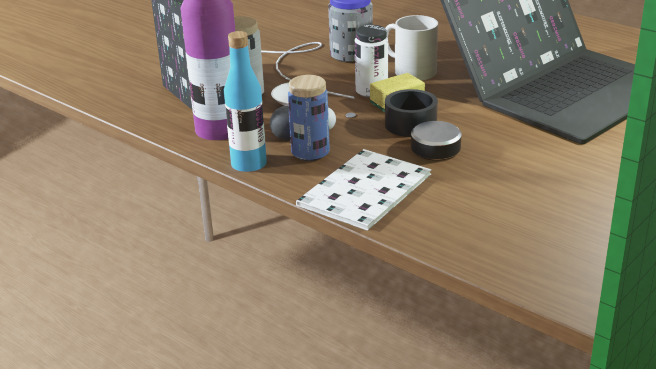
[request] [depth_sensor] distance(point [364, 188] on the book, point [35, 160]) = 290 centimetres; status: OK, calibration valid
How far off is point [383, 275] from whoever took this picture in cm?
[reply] About 350 centimetres.
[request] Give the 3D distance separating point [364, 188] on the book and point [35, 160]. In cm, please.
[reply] 290 centimetres.
